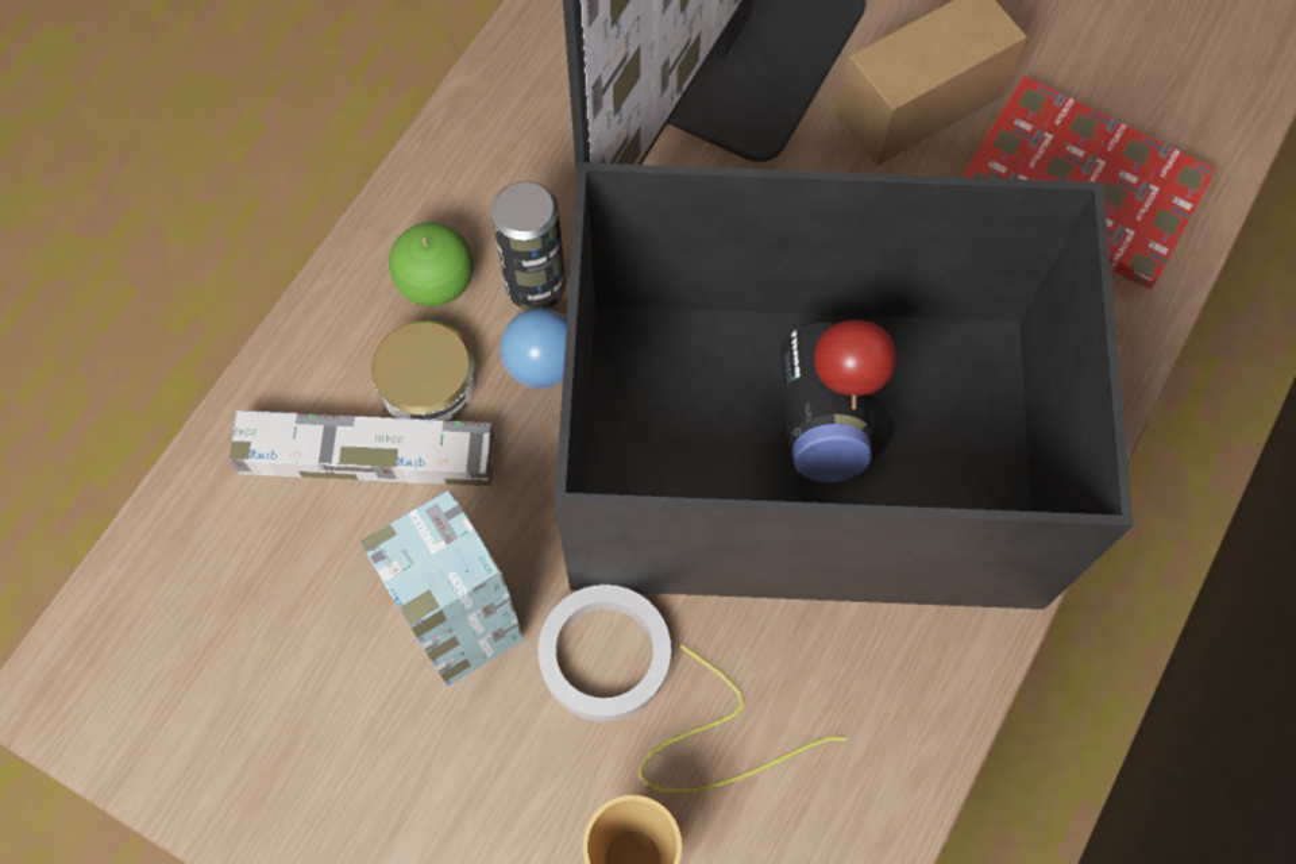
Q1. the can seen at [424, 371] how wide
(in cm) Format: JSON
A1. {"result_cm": 8.6}

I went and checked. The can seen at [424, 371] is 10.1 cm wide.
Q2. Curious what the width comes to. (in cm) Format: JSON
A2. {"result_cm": 10.1}

